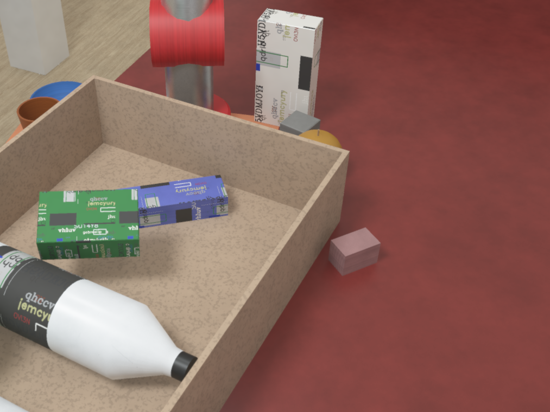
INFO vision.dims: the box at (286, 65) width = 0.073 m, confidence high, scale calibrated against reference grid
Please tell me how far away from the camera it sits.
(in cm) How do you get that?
True size ≈ 7.3 cm (given)
Edge pixels: (256, 65), (318, 71)
Size in the image = √((318 − 256)² + (71 − 65)²) = 62 px
Focal length ≈ 730 px
Depth = focal length × true size / size in the image = 730 × 7.3 / 62 = 86.0 cm
